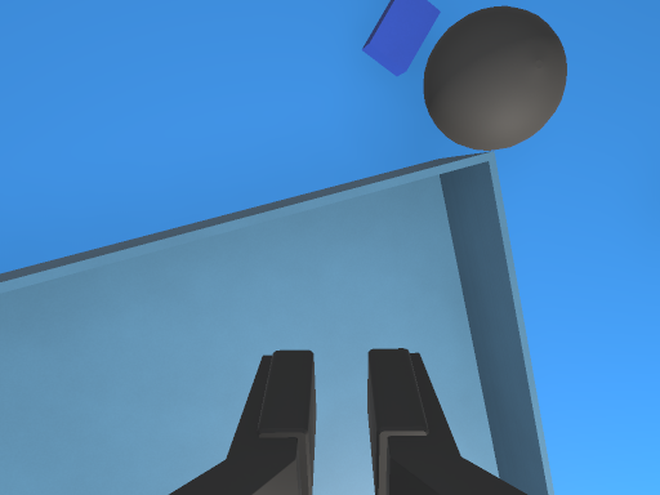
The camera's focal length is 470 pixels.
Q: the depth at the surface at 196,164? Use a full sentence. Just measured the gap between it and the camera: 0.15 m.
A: In camera coordinates, the surface at 196,164 has a depth of 0.15 m.
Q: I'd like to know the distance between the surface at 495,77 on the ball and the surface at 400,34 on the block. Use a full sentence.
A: The 3D distance between the surface at 495,77 on the ball and the surface at 400,34 on the block comes to 0.04 m.
